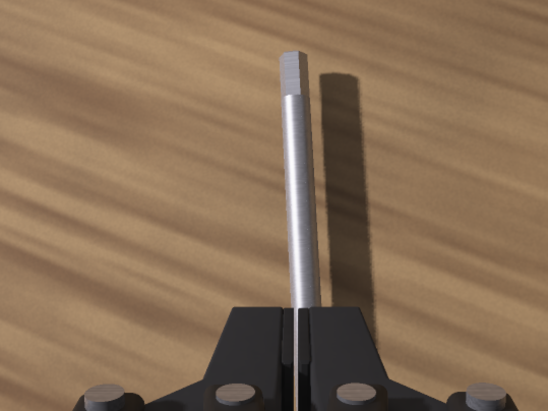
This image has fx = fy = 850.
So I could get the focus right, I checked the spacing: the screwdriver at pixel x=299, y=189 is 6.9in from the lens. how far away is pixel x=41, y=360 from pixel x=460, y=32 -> roughly 4.6in
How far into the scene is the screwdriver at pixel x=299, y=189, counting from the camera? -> 6.9in
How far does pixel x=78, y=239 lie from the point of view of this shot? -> roughly 7.7in
